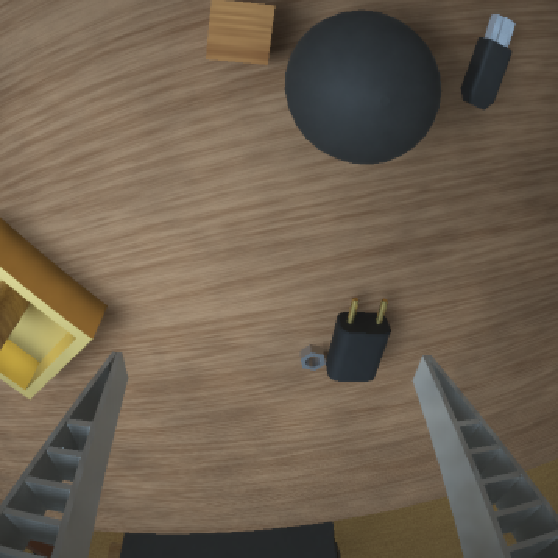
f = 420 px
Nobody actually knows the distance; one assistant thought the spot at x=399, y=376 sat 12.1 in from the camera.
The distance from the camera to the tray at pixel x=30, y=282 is 8.5 in.
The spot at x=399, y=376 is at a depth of 12.3 in.
